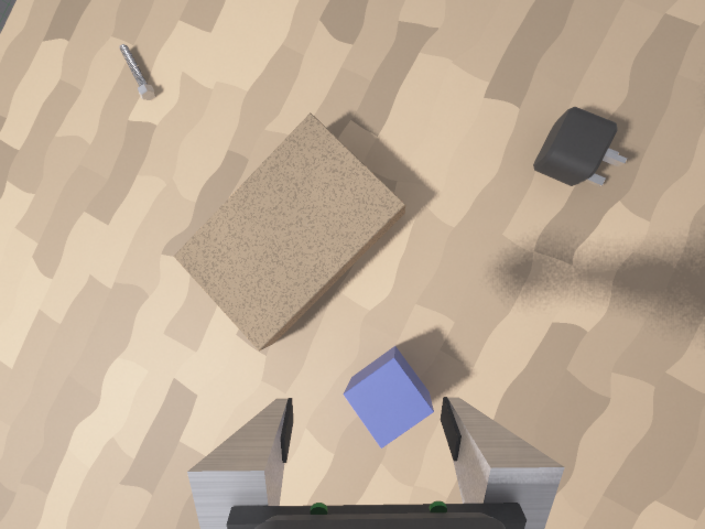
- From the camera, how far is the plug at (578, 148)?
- About 25.5 cm
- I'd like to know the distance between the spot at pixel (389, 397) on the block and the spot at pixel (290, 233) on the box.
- About 14.3 cm
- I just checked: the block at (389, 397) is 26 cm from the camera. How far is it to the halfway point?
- 13 cm
